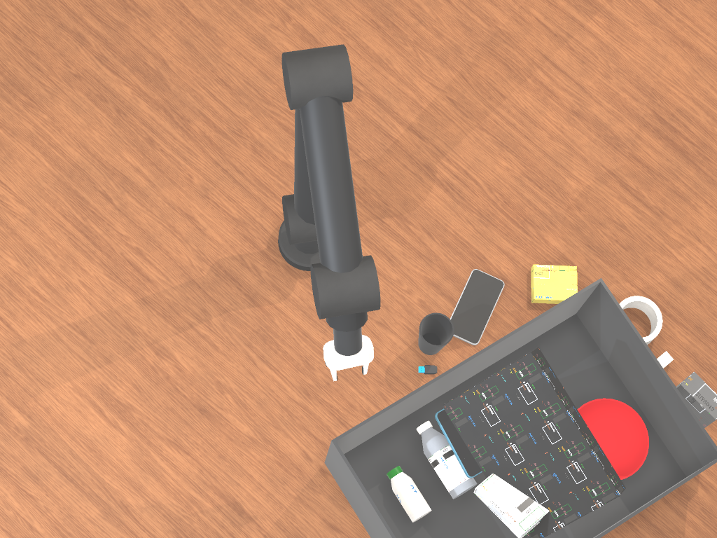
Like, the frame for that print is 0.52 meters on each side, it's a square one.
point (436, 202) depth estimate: 3.16 meters
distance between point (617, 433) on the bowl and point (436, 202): 0.59 meters
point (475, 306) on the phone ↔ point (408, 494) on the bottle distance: 0.41 meters
